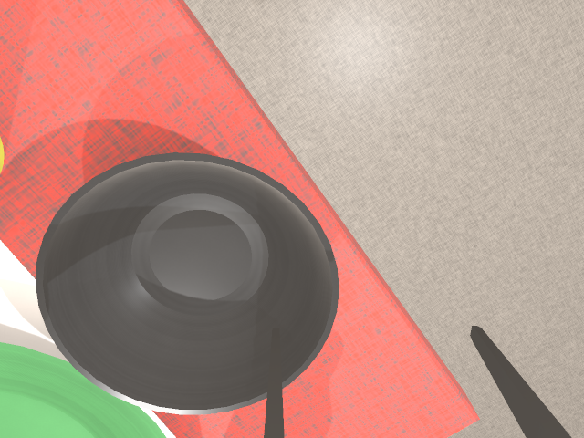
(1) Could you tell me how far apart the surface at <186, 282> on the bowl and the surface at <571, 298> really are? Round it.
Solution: 57 inches
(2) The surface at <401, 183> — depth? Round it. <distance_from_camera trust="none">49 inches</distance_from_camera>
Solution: 50 inches
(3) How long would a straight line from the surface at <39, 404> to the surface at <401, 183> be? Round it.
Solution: 43 inches
